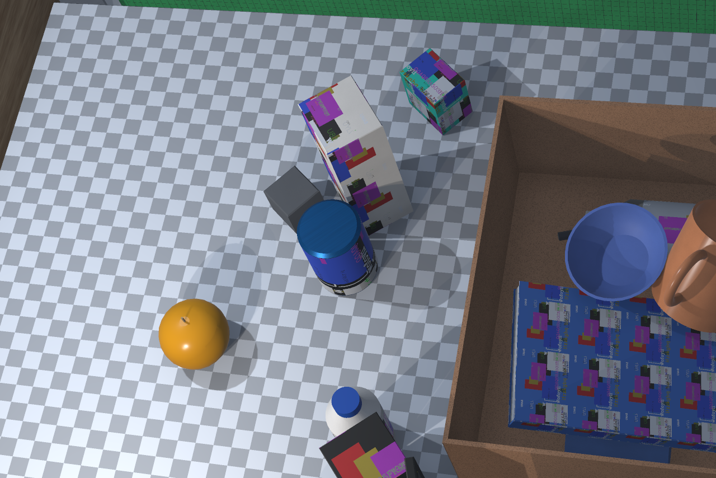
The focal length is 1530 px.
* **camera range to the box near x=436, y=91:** 1.81 meters
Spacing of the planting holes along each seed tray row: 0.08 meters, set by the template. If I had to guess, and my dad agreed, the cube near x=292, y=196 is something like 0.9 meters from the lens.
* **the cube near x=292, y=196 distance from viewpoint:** 1.81 meters
